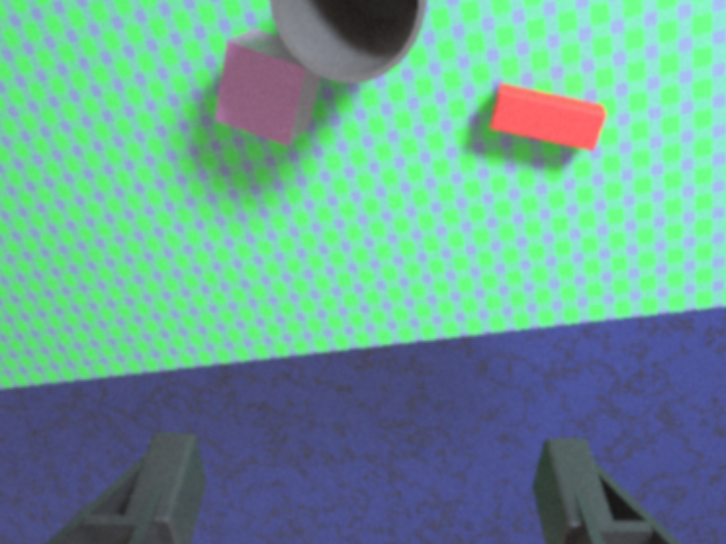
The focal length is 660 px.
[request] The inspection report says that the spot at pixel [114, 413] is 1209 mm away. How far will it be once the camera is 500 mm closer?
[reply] 709 mm.
